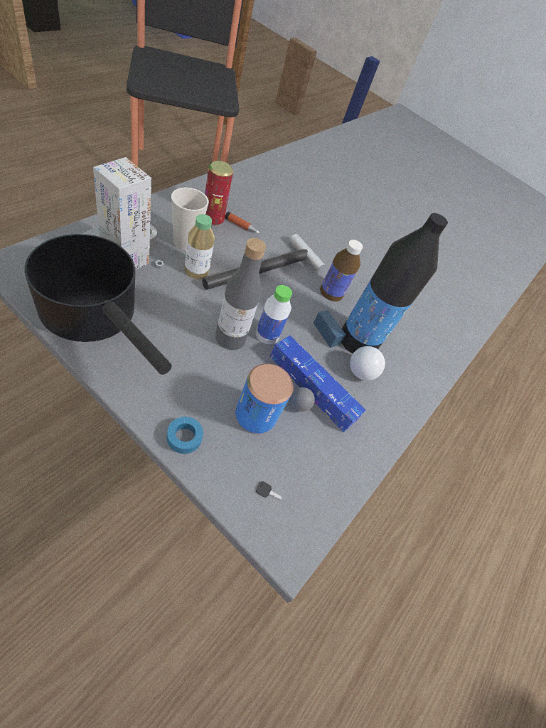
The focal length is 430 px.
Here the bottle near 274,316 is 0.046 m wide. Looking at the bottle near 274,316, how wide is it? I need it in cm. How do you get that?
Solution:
True size ≈ 4.6 cm (given)
So the width is 4.6 cm.
